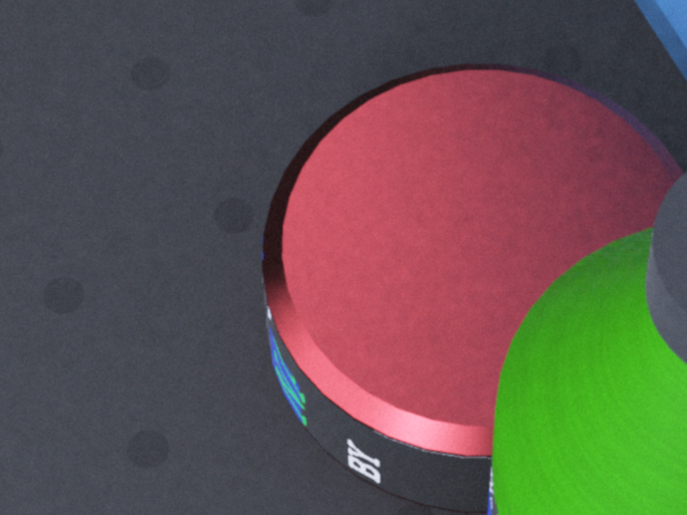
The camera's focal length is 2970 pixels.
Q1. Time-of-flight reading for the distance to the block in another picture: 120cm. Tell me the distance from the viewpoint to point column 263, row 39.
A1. 62.7cm.

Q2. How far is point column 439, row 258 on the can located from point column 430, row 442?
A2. 3.7cm.

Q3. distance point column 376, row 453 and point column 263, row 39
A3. 10.9cm.

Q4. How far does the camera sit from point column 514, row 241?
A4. 56.3cm.

